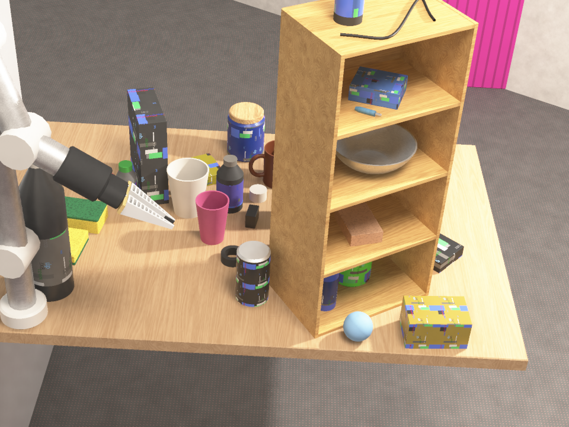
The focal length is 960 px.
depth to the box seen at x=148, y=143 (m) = 2.05
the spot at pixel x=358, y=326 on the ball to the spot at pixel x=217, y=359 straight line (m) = 1.16
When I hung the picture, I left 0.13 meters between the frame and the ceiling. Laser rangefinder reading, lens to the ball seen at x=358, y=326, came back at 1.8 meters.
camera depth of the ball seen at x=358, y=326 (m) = 1.8
